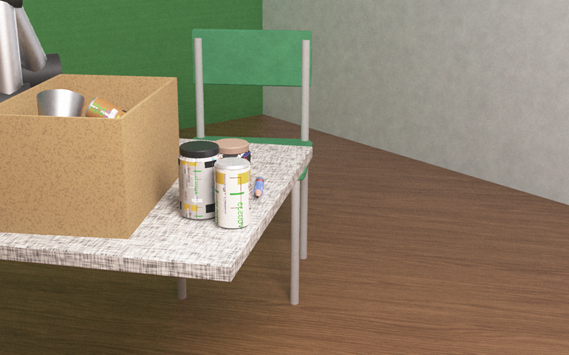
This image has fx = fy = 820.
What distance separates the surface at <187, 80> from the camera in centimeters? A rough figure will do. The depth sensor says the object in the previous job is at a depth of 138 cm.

The distance between the lens and the surface at <187, 80> is 487 cm.

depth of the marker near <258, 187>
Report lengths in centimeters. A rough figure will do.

The distance between the lens and the marker near <258, 187> is 168 cm.

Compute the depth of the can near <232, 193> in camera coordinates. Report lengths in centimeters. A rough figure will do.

The distance from the camera to the can near <232, 193> is 148 cm.

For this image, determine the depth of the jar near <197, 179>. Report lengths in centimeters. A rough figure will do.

Relative to the camera, the jar near <197, 179> sits at a depth of 152 cm.

